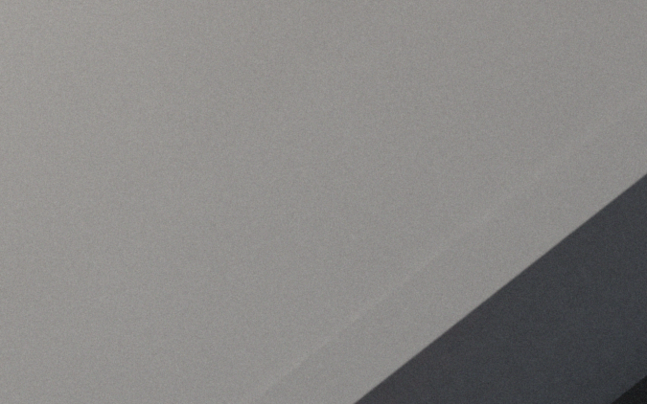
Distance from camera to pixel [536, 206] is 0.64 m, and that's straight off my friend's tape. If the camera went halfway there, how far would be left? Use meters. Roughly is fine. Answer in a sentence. It works out to 0.32 m.
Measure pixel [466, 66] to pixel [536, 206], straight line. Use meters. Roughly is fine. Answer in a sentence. Measured in 3D, the distance from pixel [466, 66] to pixel [536, 206] is 0.02 m.
